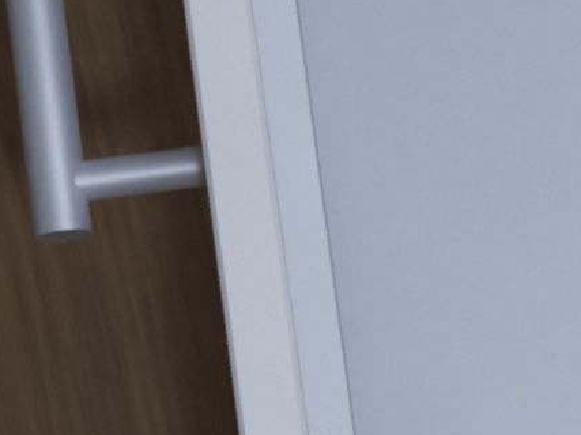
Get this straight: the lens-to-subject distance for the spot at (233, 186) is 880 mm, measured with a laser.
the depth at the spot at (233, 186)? 880 mm.
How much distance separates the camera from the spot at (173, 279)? Approximately 1367 mm.
